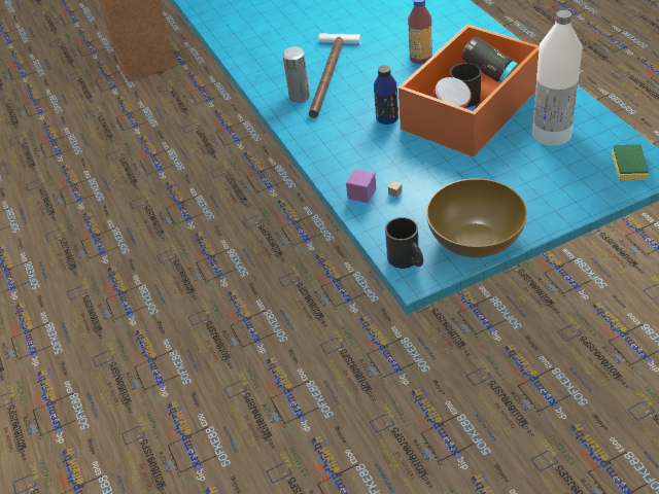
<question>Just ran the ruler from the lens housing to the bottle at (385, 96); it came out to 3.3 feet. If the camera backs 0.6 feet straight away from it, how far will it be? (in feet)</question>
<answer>3.9 feet</answer>
